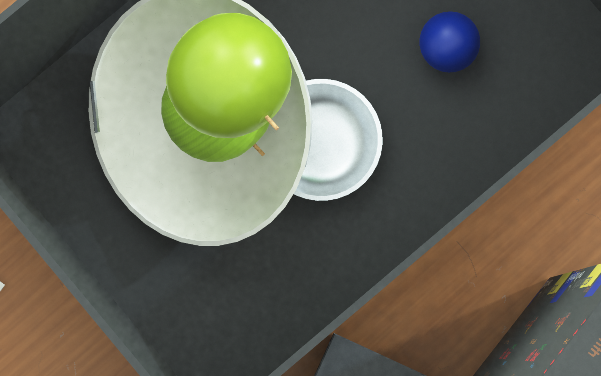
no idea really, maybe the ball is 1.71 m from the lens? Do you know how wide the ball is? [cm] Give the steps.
Depth ≈ 111.5 cm
Edges: (419, 41), (480, 41)
Size in pixels = 480 - 419 = 61 px
Focal length ≈ 1720 px
True size = depth × size in pixels / focal length = 111.5 × 61 / 1720 = 4.0 cm
